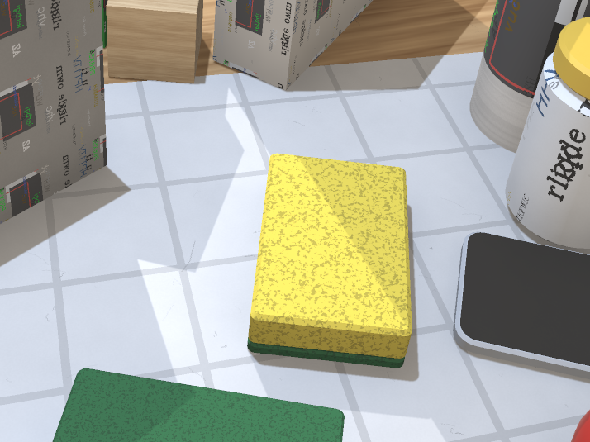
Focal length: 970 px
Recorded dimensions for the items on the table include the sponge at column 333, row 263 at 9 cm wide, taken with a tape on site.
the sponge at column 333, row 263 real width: 9 cm.
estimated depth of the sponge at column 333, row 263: 57 cm.
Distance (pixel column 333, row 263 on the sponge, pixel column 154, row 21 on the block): 24 cm.
